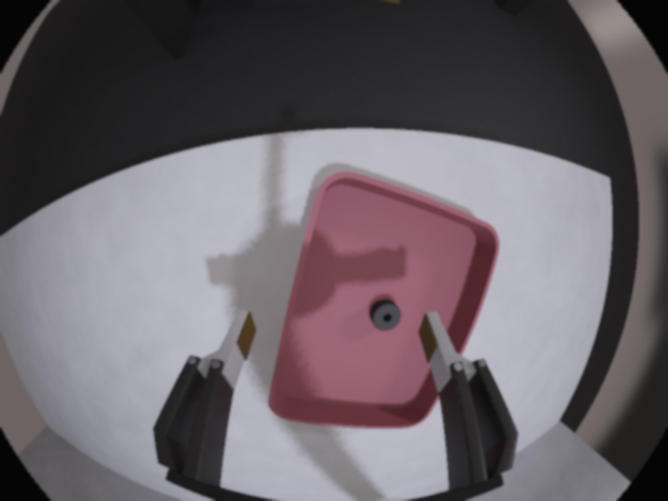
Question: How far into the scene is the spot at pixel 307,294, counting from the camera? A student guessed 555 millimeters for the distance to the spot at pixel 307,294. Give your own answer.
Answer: 201 millimeters

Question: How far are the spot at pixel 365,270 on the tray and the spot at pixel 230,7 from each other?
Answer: 1452 millimeters

